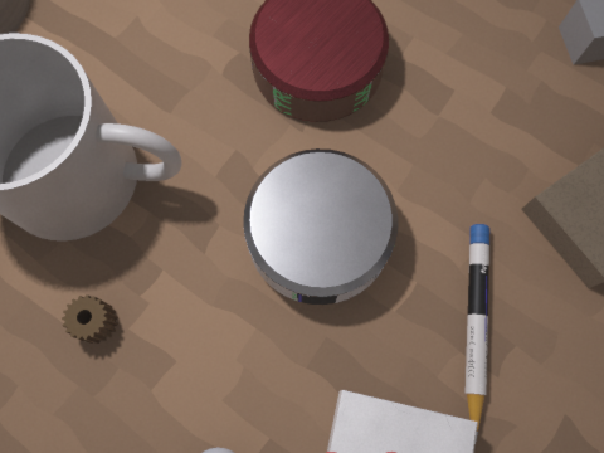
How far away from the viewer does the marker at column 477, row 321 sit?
12.9 inches
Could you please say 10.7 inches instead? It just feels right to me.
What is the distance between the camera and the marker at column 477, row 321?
12.9 inches
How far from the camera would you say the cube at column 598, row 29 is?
14.3 inches
